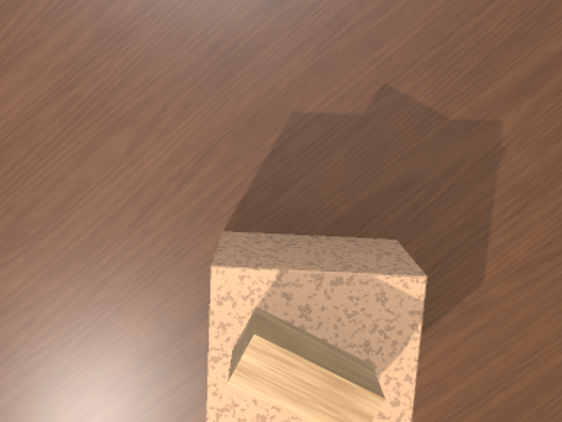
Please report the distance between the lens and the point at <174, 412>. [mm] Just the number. 474
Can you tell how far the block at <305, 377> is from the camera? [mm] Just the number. 326
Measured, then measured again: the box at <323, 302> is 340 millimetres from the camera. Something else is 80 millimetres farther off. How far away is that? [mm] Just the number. 420
